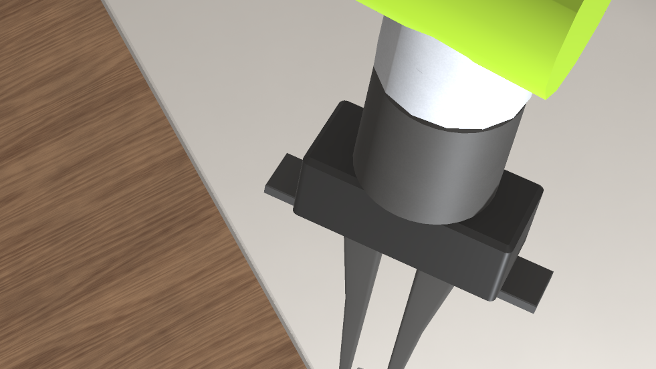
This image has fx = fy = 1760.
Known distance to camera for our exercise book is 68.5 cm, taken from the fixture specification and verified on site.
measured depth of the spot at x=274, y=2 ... 132.6 cm.
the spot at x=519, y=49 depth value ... 63.4 cm.
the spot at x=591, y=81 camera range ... 129.9 cm.
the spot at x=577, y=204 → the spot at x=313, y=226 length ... 19.1 cm.
